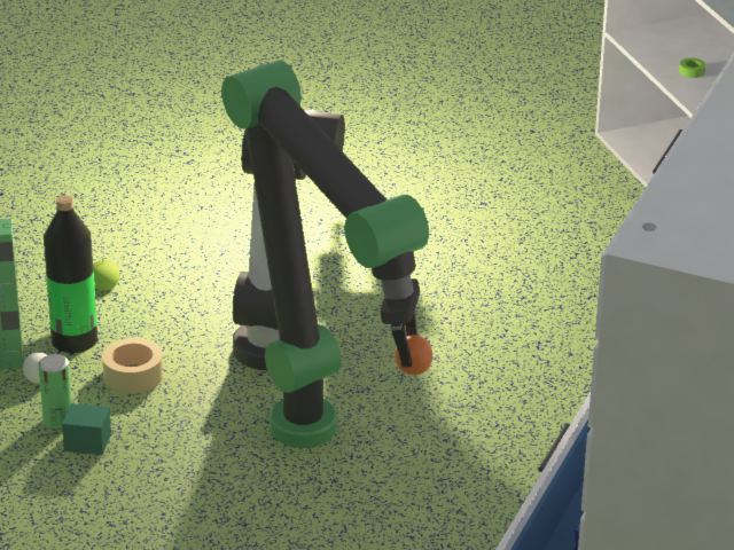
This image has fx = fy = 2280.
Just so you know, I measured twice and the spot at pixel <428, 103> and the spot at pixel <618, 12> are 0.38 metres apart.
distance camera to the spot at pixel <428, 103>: 3.8 metres
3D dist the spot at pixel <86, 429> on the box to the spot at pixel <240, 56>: 1.13 metres
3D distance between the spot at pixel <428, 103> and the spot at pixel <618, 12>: 0.38 metres
